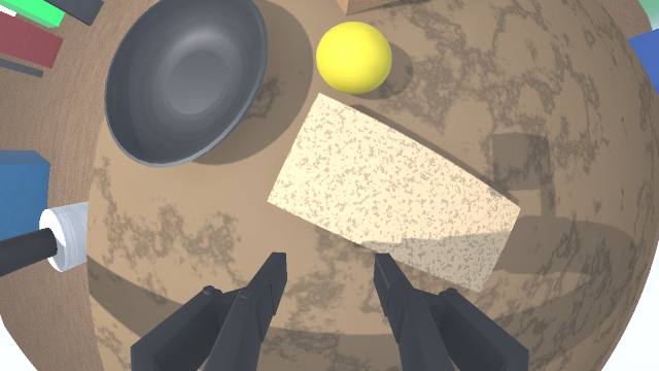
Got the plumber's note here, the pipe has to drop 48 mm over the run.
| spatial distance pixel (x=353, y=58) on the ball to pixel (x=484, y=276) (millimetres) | 189 |
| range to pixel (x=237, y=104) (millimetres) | 185 |
